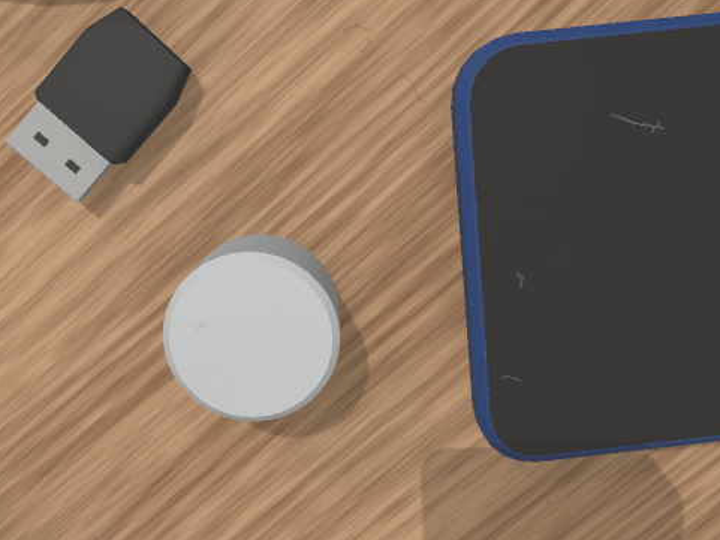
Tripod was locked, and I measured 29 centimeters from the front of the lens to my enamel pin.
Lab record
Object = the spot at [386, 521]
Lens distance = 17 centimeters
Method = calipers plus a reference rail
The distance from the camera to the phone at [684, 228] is 15 centimeters.
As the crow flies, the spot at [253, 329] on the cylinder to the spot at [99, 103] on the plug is 5 centimeters.
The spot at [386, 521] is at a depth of 17 centimeters.
